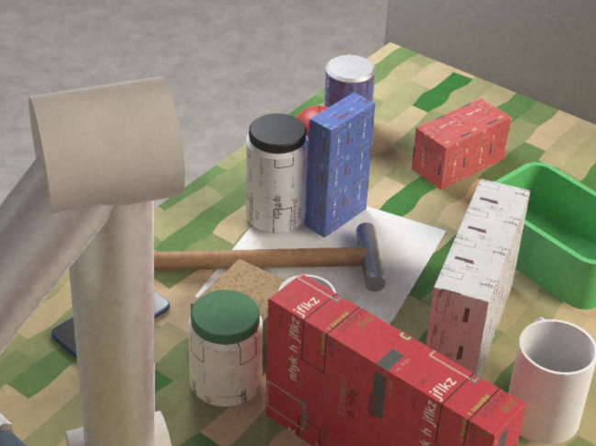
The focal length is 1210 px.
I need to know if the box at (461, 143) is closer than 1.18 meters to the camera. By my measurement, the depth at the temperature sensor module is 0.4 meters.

no

